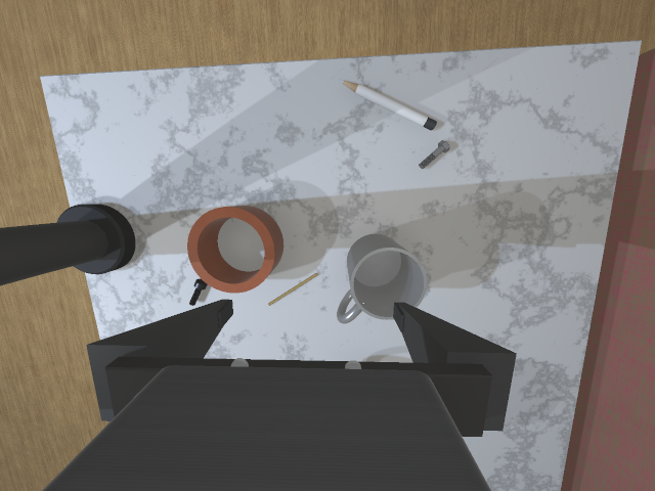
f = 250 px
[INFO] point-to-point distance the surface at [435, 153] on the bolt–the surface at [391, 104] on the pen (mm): 74
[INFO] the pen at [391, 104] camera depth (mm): 274
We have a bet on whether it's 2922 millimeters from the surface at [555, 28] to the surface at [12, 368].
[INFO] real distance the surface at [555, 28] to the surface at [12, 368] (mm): 2891
